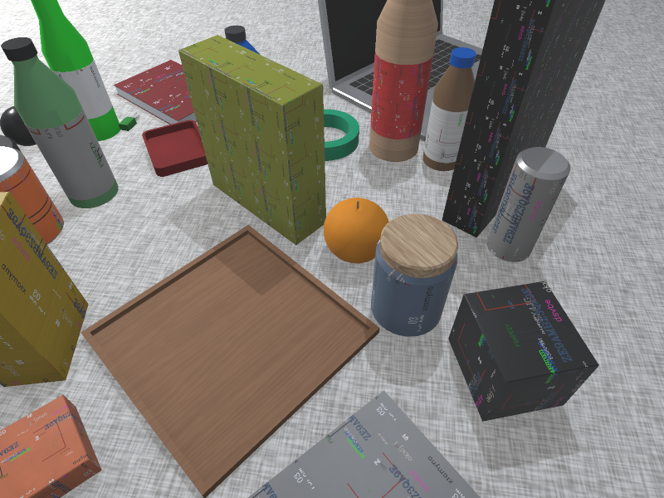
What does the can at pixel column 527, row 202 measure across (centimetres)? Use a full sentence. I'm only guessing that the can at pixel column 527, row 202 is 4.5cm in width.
The can at pixel column 527, row 202 has a width of 5.1 centimetres.
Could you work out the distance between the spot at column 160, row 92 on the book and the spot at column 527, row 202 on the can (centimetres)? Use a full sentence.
The vector from the spot at column 160, row 92 on the book to the spot at column 527, row 202 on the can has a length of 63.3 centimetres.
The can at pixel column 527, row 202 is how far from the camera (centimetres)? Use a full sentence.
The depth of the can at pixel column 527, row 202 is 47.6 centimetres.
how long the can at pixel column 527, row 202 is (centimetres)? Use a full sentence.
Along its longest axis, the can at pixel column 527, row 202 measures 13.7 centimetres.
